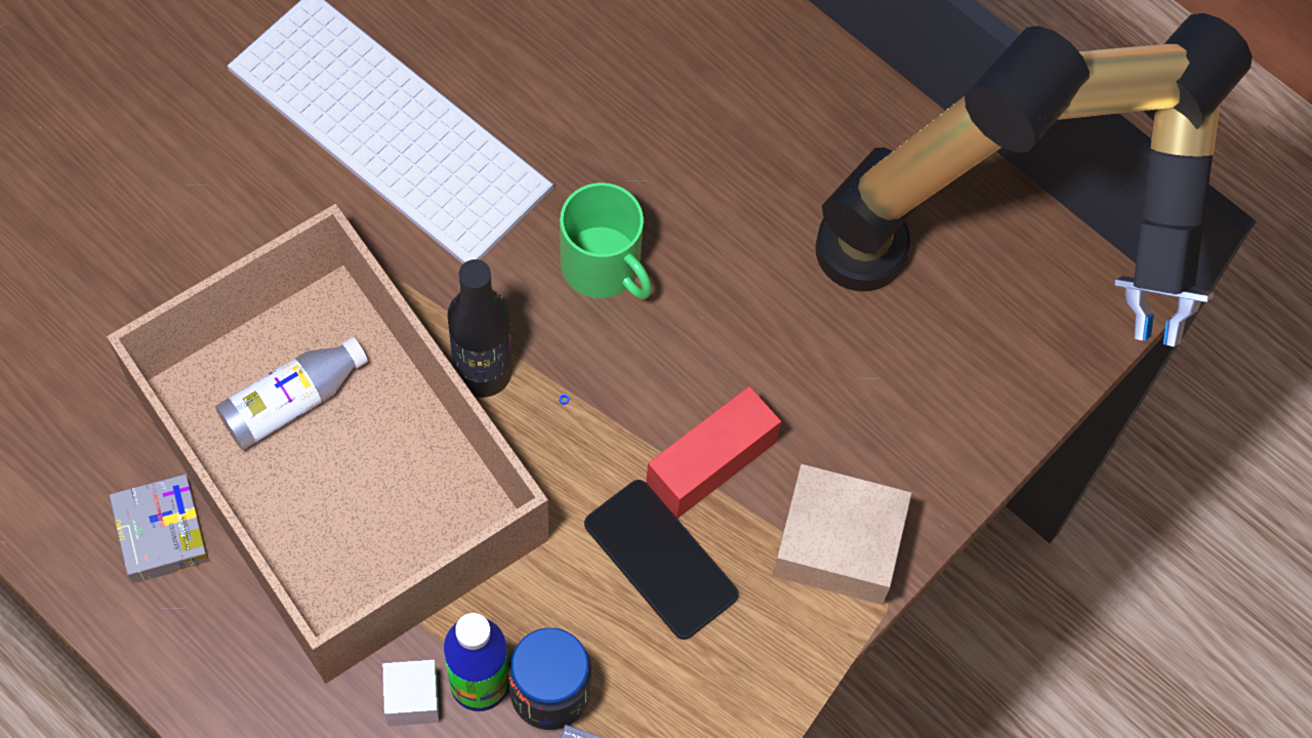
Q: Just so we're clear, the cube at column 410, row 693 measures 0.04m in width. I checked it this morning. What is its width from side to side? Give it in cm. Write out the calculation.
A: Physical size = 4.0 cm (your figure)
So the width is 4.0 cm.
